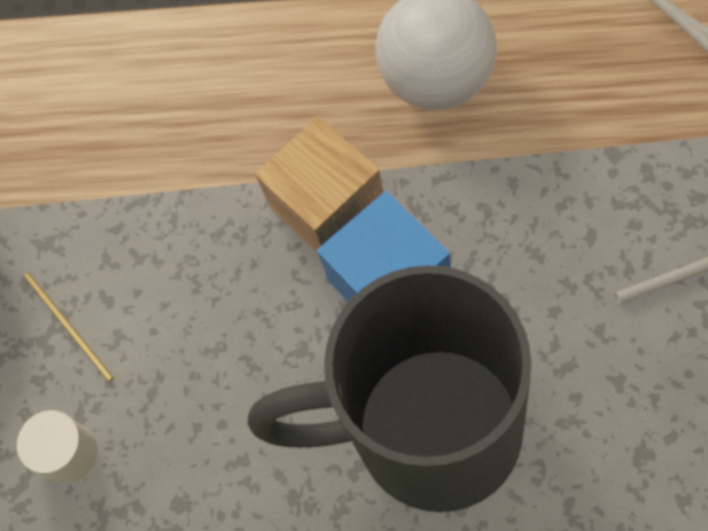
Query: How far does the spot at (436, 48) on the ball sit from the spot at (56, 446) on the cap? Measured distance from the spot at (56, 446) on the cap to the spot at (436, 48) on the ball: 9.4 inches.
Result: 9.4 inches
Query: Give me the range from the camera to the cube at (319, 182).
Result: 19.6 inches
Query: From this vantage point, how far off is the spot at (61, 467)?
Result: 18.9 inches
